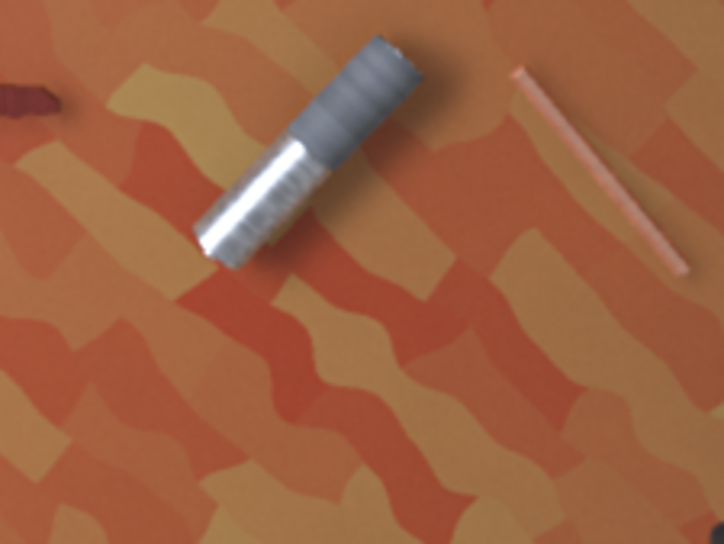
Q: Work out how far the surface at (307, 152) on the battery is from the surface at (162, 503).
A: I get 2.8 inches.
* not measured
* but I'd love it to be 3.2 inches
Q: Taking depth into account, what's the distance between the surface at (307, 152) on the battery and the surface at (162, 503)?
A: About 2.8 inches apart.
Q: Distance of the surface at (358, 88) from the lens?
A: About 8.3 inches from the camera.
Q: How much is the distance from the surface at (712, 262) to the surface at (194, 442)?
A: That's roughly 3.7 inches.
